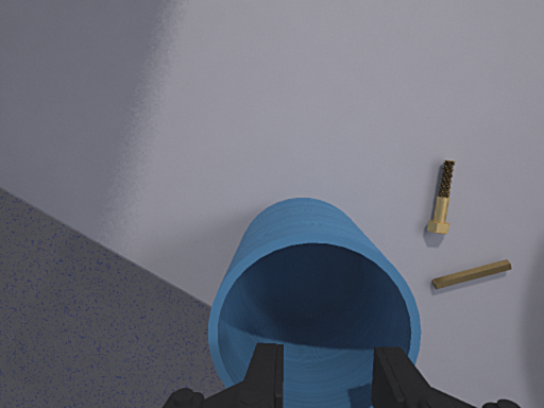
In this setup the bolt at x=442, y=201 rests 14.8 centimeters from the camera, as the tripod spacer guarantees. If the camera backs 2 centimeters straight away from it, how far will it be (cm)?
16.8 centimeters

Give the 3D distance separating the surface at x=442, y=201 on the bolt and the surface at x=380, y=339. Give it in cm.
6.4 centimeters

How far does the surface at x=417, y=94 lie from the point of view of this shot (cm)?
14.8 centimeters

